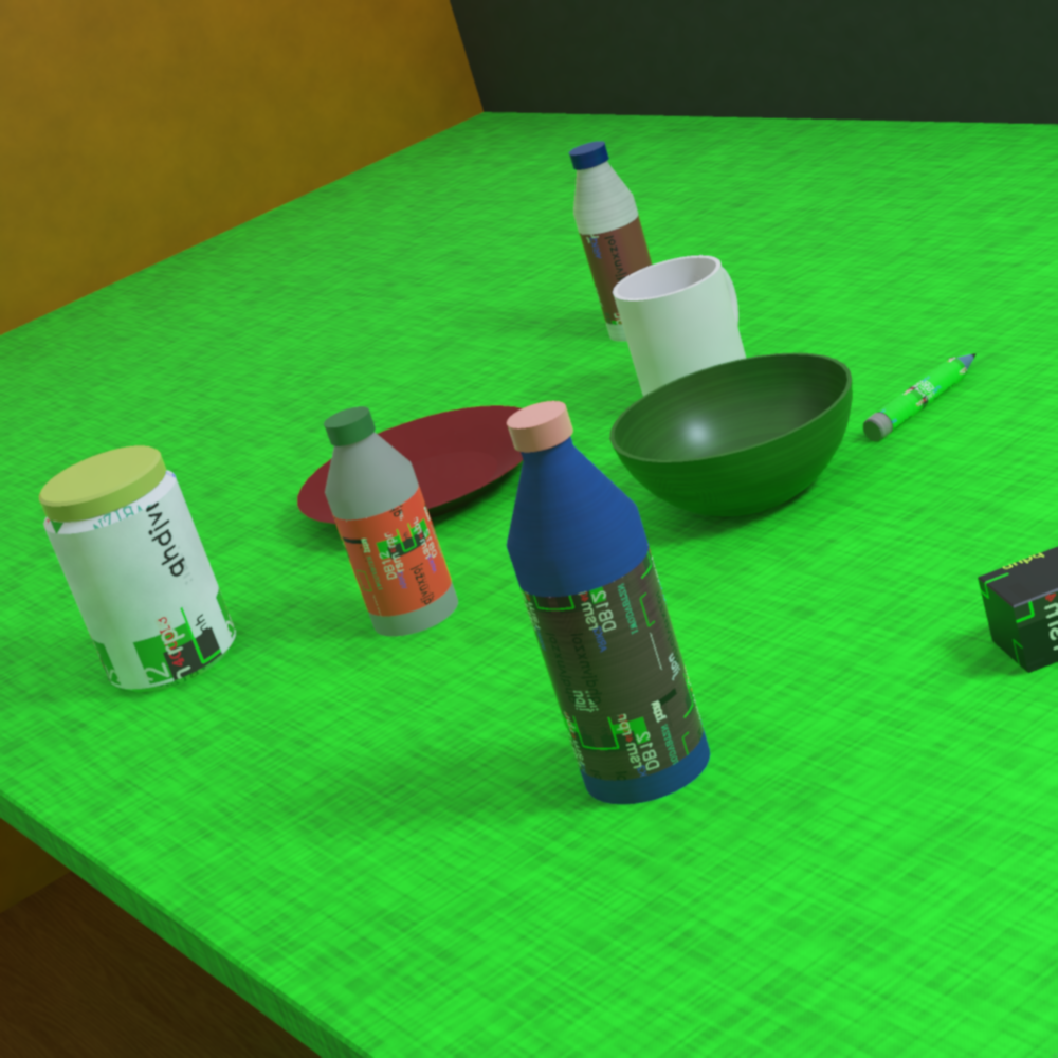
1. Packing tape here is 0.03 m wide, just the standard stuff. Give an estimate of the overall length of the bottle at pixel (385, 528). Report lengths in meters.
0.15 m
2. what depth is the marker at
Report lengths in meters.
1.43 m
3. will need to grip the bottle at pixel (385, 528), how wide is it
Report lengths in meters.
0.06 m
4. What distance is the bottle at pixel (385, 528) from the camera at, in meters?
1.33 m
